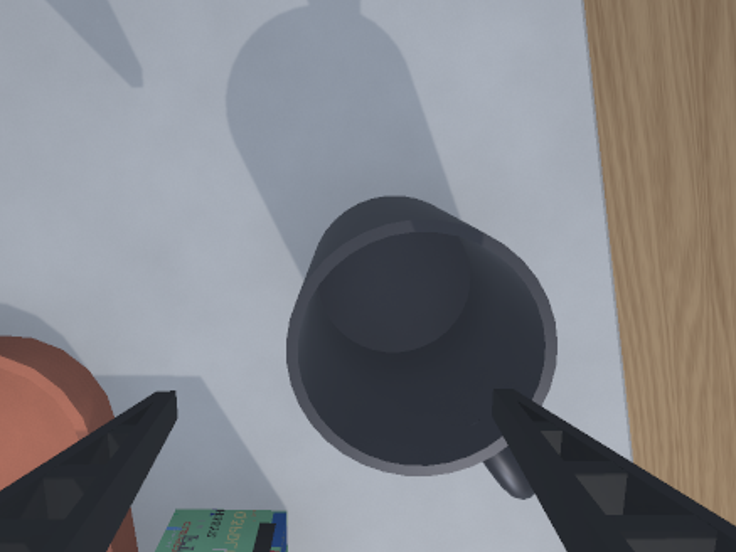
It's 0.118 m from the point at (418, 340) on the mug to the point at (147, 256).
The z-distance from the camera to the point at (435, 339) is 0.213 m.
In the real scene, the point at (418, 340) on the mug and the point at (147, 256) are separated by 0.118 m, point to point.
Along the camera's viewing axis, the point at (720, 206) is 0.916 m out.
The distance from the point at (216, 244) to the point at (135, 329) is 0.052 m.
